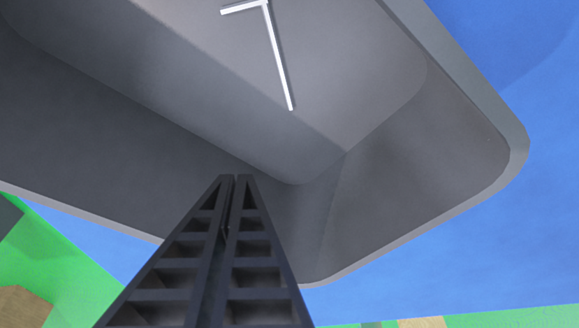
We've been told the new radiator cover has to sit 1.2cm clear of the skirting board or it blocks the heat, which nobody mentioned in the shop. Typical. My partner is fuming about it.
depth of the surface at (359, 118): 18.7cm
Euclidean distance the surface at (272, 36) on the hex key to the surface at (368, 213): 10.9cm
